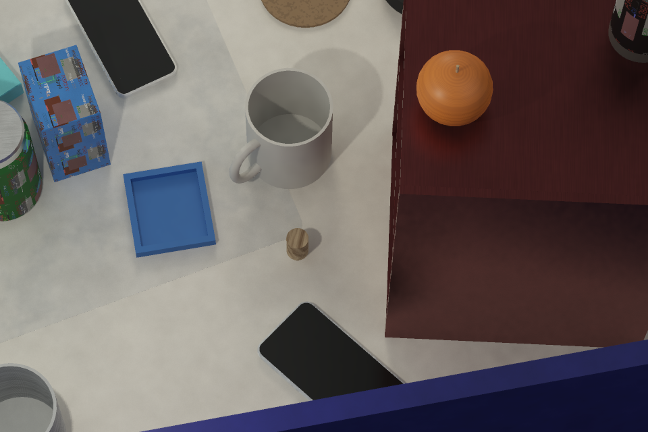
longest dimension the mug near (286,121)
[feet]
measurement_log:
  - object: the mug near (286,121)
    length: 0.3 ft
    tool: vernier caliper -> 0.3
